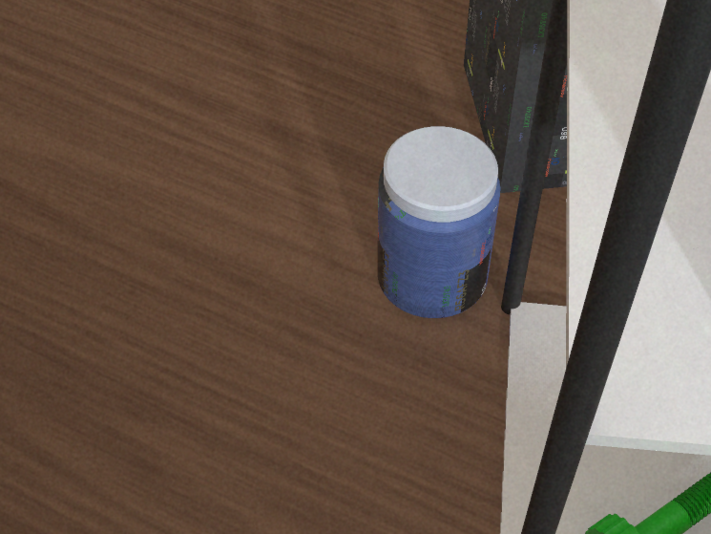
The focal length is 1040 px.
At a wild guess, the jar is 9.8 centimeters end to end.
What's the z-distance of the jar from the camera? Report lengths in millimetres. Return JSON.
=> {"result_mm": 656}
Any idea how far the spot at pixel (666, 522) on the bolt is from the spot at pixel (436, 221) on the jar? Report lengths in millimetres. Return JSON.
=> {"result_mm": 229}
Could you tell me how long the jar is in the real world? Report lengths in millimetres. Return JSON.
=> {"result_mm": 135}
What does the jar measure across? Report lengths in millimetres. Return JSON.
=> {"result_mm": 77}
